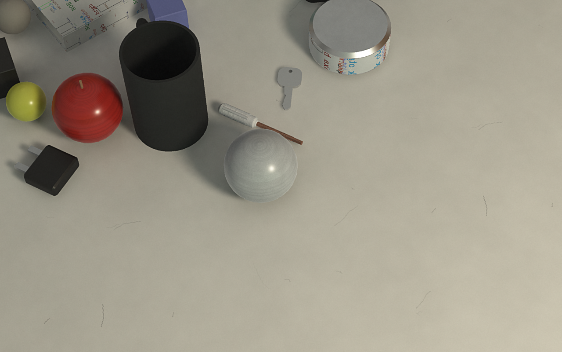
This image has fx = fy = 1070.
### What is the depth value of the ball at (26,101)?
Depth: 1056 millimetres.

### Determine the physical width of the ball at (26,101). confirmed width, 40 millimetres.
40 millimetres wide.

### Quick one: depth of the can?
The depth is 1125 millimetres.

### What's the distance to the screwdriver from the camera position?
The depth is 1097 millimetres.

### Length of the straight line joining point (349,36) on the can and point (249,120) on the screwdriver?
Straight line: 140 millimetres.

